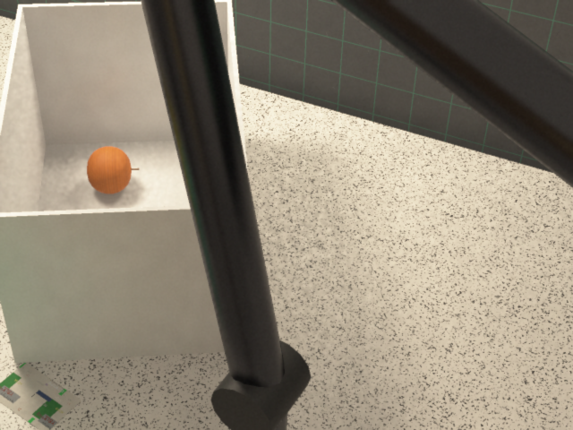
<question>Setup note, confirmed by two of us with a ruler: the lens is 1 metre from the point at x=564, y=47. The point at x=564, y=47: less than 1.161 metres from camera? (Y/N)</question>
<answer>Y</answer>
